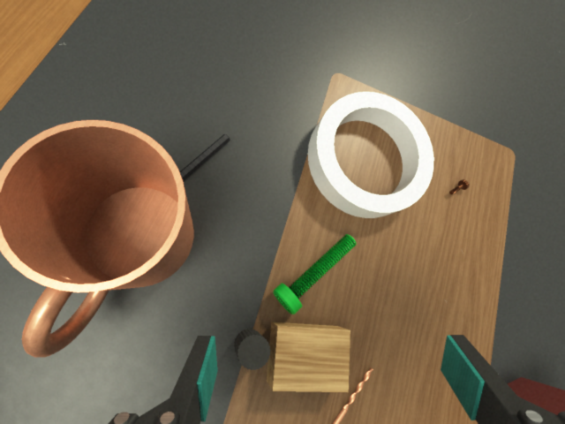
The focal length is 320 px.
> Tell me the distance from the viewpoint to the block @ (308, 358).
21.9 centimetres
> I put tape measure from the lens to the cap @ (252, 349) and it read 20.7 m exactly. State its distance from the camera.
It looks closer to 20.7 centimetres, so I'd double-check that 20.7 m.
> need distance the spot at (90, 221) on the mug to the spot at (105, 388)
11 centimetres
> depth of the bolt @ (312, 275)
23.9 centimetres
